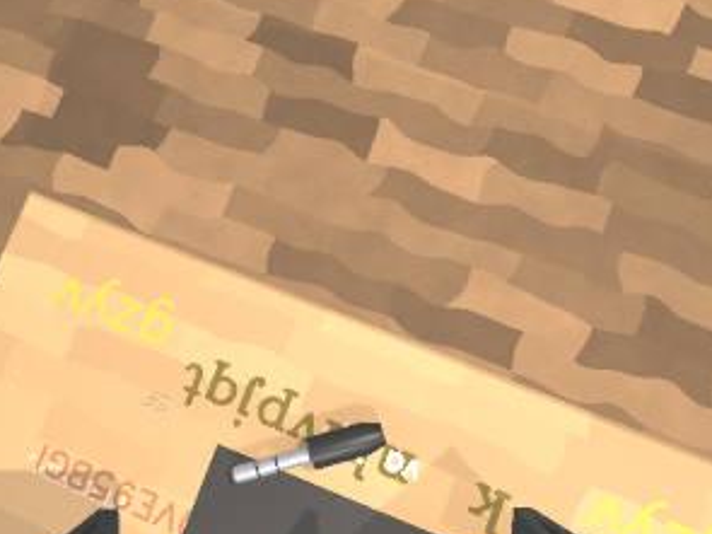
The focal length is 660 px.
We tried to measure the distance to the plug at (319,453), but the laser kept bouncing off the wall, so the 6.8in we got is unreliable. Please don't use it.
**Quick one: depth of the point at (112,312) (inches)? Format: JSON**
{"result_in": 10.1}

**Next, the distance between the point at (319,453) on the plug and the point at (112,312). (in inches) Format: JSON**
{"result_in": 3.9}

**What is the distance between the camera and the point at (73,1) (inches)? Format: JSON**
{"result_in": 42.1}

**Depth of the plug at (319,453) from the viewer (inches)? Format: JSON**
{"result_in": 9.3}

